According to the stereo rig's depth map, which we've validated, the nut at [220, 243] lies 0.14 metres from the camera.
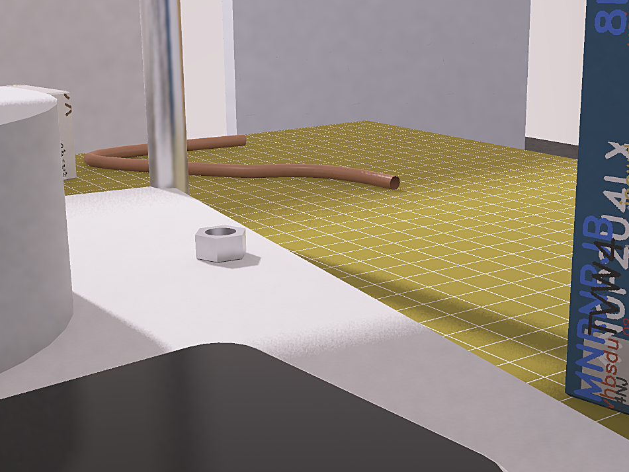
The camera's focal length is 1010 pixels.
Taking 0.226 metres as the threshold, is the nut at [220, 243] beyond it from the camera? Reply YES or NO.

NO

